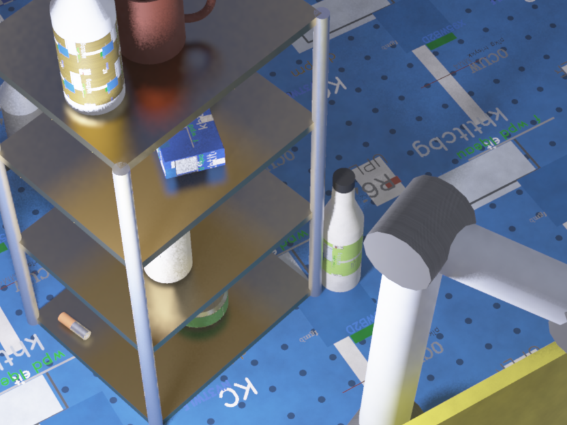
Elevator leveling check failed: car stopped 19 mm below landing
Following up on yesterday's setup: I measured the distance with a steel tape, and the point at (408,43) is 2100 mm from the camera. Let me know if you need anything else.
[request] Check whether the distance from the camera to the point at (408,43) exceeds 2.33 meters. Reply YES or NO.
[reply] NO.
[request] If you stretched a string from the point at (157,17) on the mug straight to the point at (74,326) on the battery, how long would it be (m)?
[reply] Approx. 0.52 meters.
